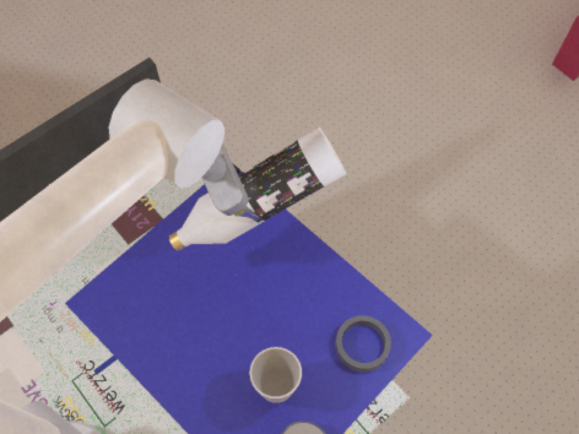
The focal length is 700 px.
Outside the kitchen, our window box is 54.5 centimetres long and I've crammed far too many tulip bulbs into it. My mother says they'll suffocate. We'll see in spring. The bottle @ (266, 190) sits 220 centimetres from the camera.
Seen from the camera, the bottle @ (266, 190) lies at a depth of 220 centimetres.
